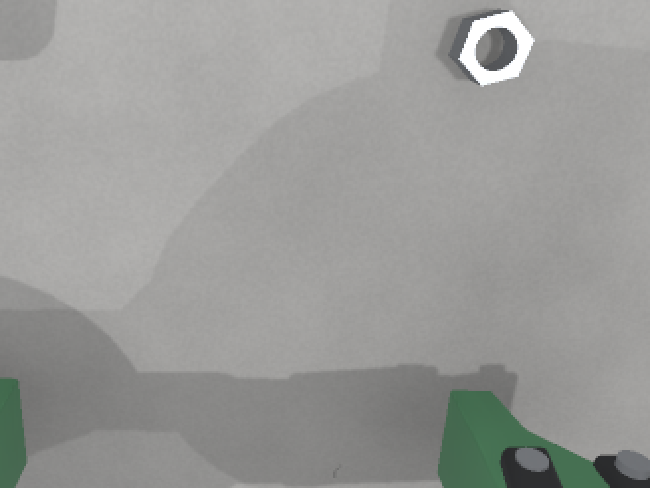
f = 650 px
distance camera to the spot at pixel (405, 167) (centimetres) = 10.8
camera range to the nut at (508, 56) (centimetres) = 10.1
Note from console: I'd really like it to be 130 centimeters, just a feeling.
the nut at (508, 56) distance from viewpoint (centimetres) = 10.1
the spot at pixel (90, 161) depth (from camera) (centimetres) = 10
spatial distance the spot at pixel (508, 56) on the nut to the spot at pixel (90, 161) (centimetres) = 6.6
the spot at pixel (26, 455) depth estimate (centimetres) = 12
